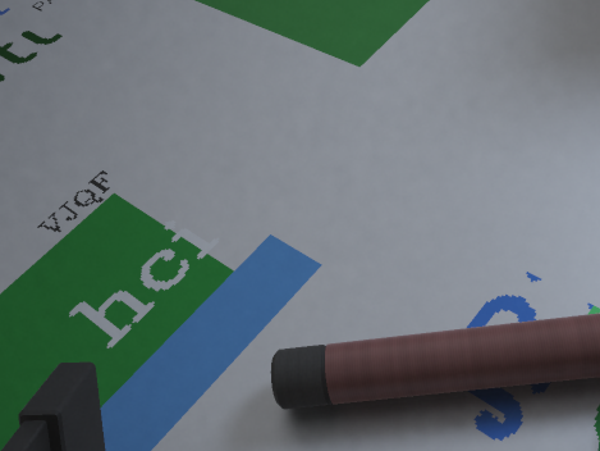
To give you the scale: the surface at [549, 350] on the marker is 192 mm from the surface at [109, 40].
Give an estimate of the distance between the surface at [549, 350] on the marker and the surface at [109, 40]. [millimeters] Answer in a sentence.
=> You said it's 192 mm.
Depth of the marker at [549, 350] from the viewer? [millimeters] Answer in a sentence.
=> The camera is 155 mm from the marker at [549, 350].
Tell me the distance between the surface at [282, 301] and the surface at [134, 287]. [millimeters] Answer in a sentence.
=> I get 41 mm.
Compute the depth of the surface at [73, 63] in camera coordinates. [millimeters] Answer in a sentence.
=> That's 276 mm.
